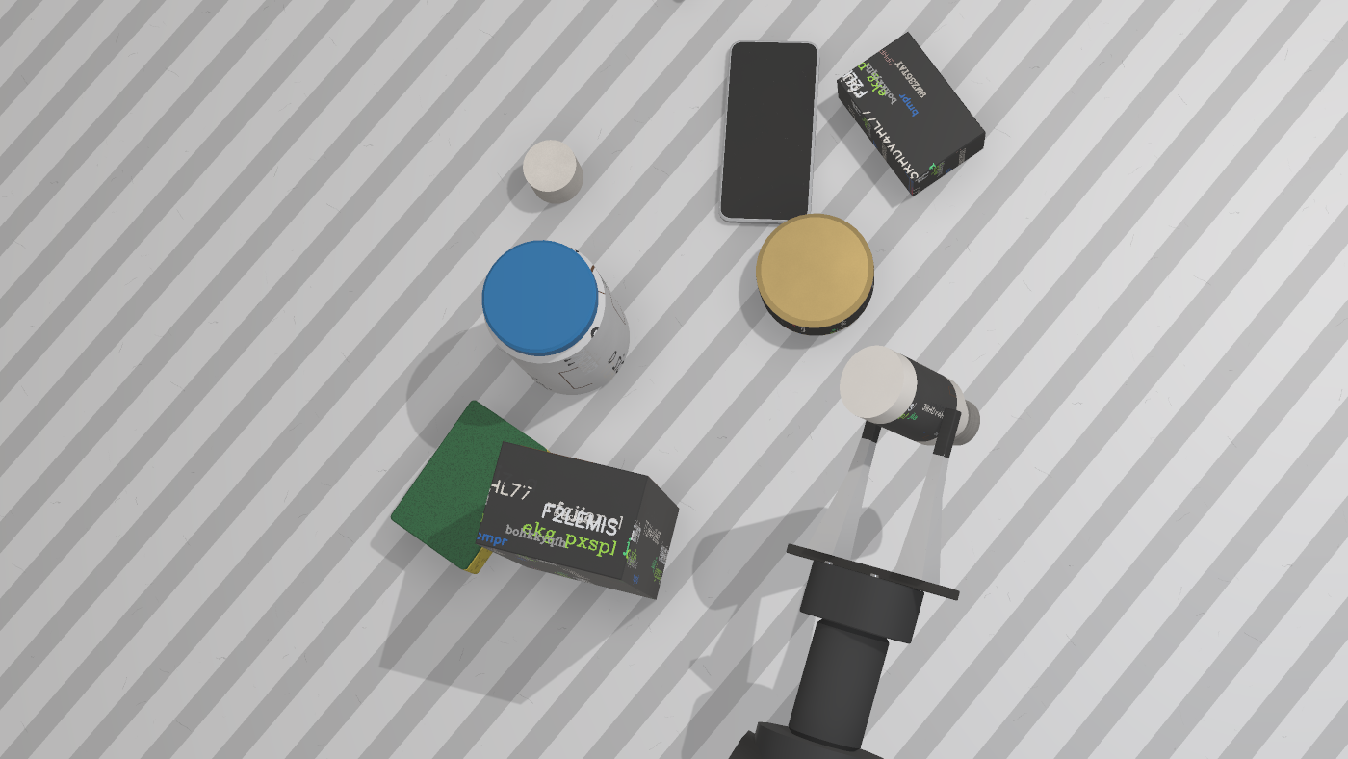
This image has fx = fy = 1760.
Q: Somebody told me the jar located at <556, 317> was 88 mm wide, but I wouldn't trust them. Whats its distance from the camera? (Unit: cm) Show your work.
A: Physical span ~ 8.3 cm
Edges: (513, 359), (599, 274)
Span in the image = sqrt((599 - 513)**2 + (359 - 274)**2) = 121 px
Depth = focal length * physical span / span in the image = 1760 * 8.3 / 121 = 120.7 cm
